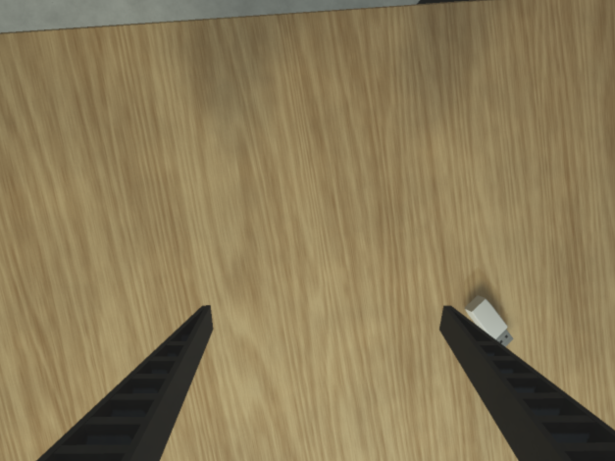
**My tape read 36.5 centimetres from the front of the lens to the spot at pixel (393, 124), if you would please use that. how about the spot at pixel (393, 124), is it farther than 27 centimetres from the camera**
Yes.

